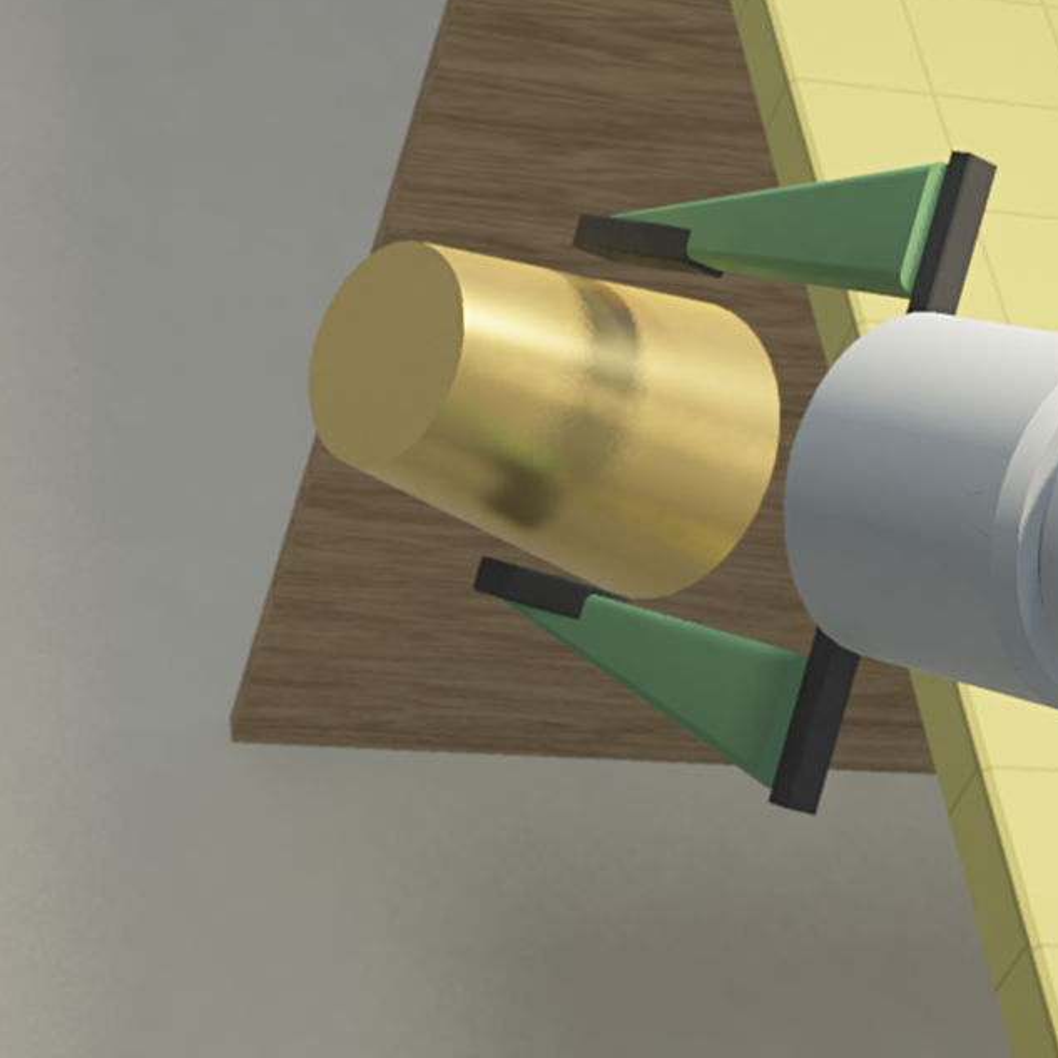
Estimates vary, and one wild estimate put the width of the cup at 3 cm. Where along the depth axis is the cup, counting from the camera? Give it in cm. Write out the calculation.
Real size ≈ 6.1 cm
Edges: (487, 531), (599, 280)
Size in the image = √((599 - 487)² + (531 - 280)²) = 275 px
Focal length ≈ 2940 px
Distance from the camera = focal length × real size / size in the image = 2940 × 6.1 / 275 = 65.2 cm
